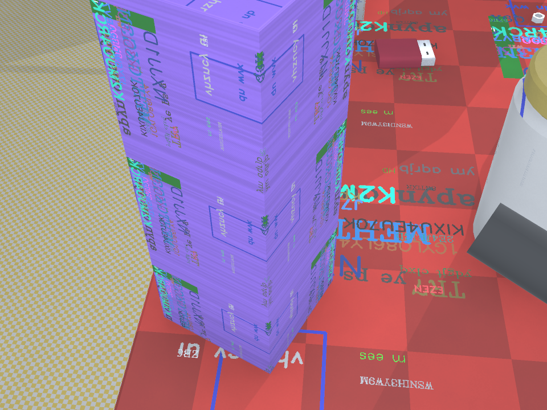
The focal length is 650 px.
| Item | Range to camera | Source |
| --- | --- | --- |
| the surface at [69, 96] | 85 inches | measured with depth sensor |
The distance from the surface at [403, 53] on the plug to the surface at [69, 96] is 68 inches.
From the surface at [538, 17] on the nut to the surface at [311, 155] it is 19 inches.
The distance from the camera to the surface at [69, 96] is 85 inches.
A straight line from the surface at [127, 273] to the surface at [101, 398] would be 13 inches long.
